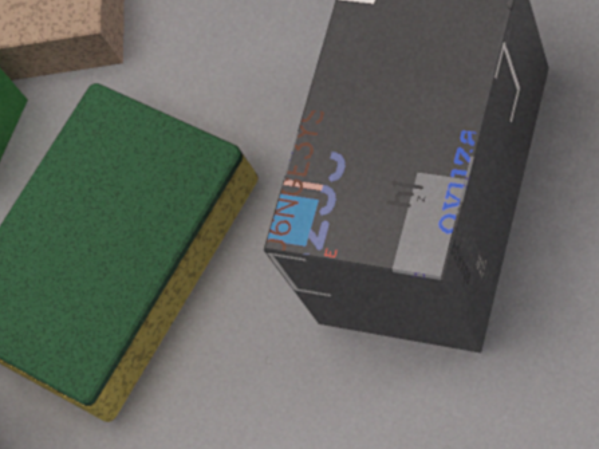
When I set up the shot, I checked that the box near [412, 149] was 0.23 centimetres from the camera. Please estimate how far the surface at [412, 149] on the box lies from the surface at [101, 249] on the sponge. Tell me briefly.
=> That's roughly 14.1 centimetres.
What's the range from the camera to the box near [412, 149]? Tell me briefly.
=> I think there's been a mix-up: it looks like 59.6 centimetres, not 0.23 centimetres.
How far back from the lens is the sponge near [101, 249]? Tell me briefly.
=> Roughly 67 centimetres.
